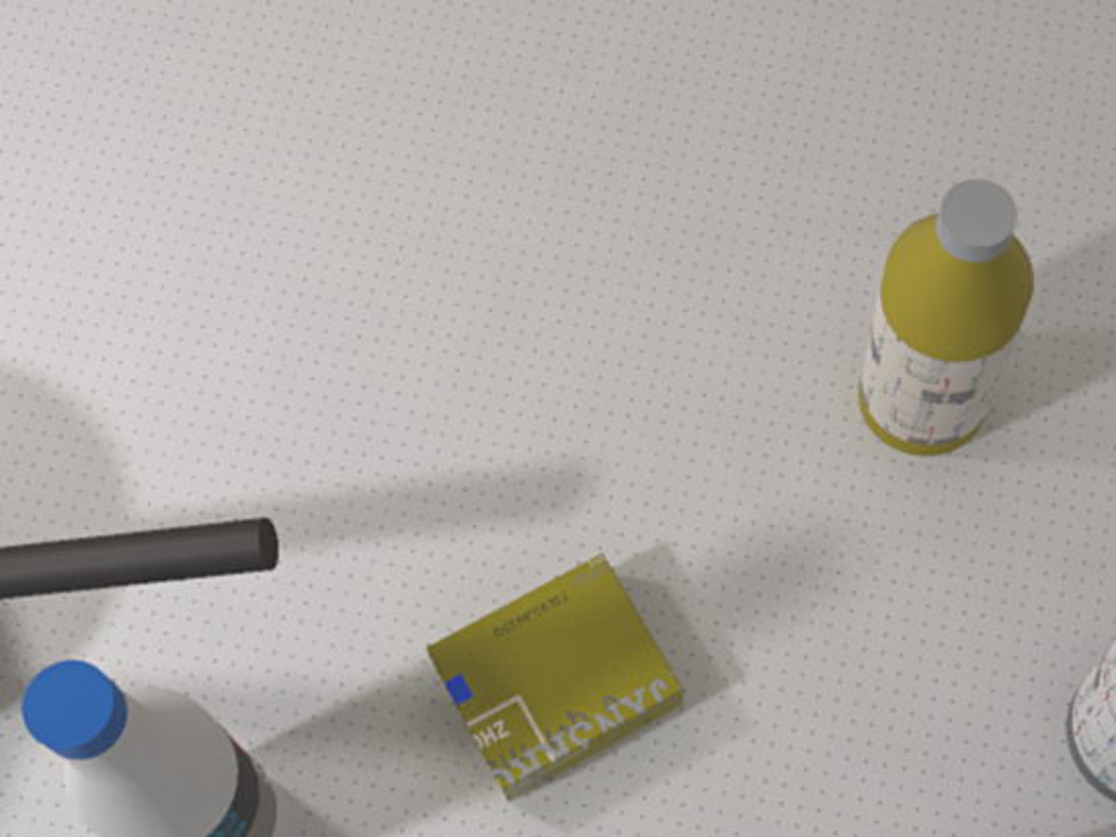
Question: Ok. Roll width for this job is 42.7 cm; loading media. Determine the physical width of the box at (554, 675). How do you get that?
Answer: Distance from the camera ≈ 82.2 cm
Opposite edges: (467, 724), (644, 625)
Apparent size = √((644 - 467)² + (724 - 625)²) = 203 px
Focal length ≈ 1870 px
Physical size = distance from the camera × apparent size / focal length = 82.2 × 203 / 1870 = 8.9 cm
